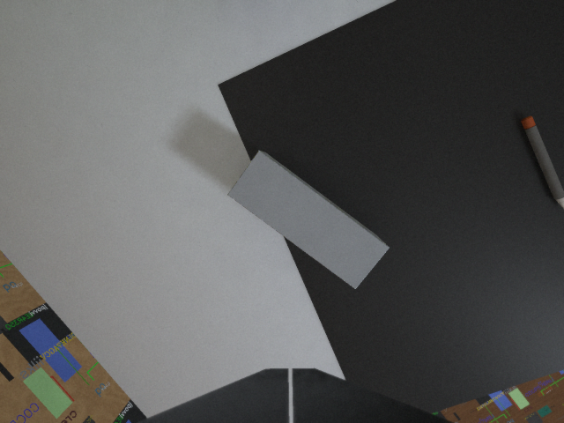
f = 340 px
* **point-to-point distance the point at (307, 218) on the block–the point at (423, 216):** 13.9 cm
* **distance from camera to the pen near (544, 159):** 34.4 cm
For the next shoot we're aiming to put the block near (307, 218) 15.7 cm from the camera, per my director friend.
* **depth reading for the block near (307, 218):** 31.7 cm
